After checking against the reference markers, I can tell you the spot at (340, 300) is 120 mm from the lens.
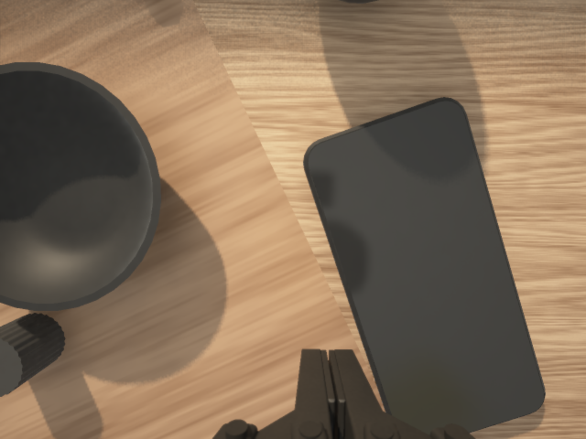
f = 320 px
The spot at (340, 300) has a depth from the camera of 120 mm.
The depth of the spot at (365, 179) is 109 mm.
